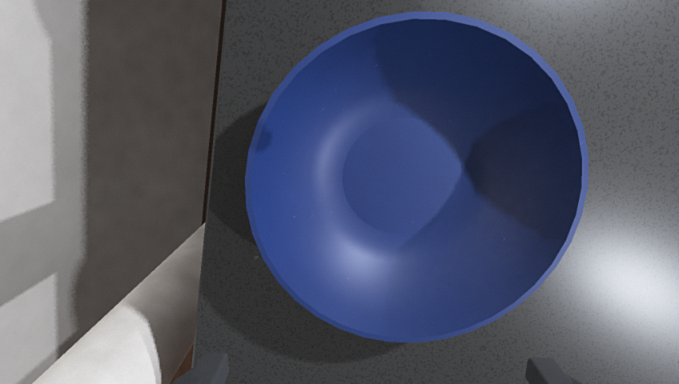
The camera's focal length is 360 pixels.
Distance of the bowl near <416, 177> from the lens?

8.7 in

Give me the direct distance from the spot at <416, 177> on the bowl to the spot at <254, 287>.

5.2 in

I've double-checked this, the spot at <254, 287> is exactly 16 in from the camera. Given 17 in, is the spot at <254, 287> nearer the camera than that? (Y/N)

Y

